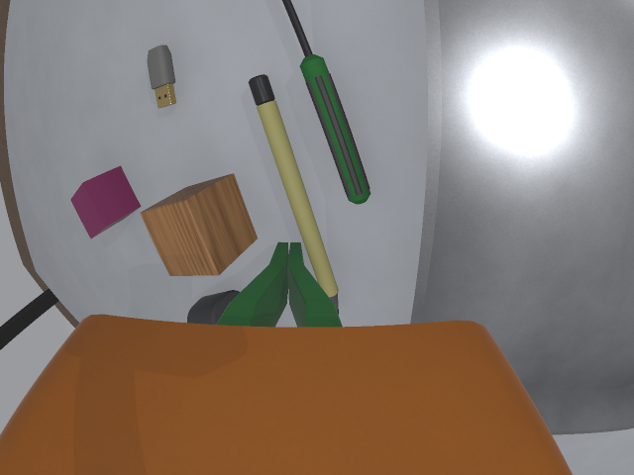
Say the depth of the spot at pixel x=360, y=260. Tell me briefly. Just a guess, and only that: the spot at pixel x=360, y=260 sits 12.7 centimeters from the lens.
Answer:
Relative to the camera, the spot at pixel x=360, y=260 sits at a depth of 15.9 centimeters.
